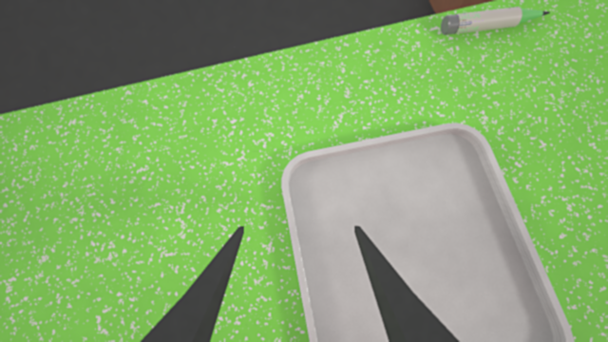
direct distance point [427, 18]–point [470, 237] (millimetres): 213
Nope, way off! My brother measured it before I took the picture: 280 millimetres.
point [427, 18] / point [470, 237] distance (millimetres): 280
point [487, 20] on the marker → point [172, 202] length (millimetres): 426
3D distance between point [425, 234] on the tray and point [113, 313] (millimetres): 317
